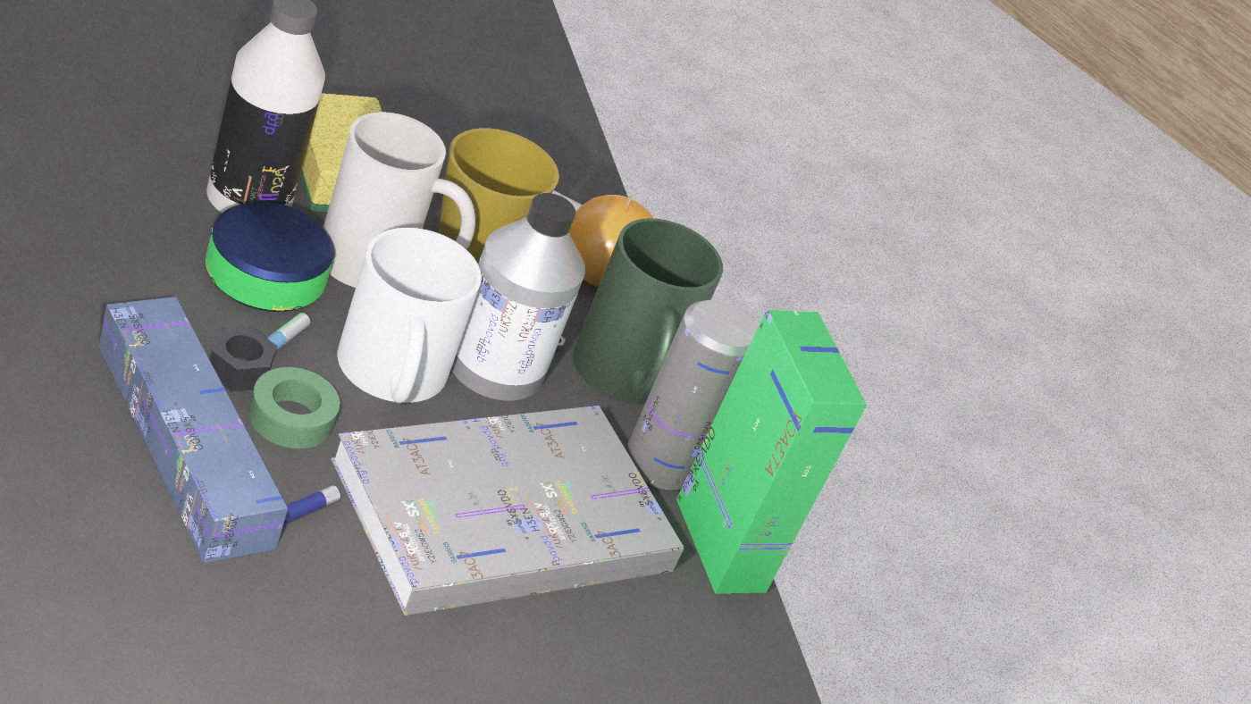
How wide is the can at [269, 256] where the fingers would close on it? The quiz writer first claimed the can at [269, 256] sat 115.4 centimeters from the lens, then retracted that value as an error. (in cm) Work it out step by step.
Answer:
Depth: about 132.5 cm
Opposite edges: (209, 241), (329, 271)
Apparent span = sqrt((329 - 209)^2 + (271 - 241)^2) = 124 px
Focal length: about 1940 px
True span = depth * apparent span / focal length = 132.5 * 124 / 1940 = 8.5 cm
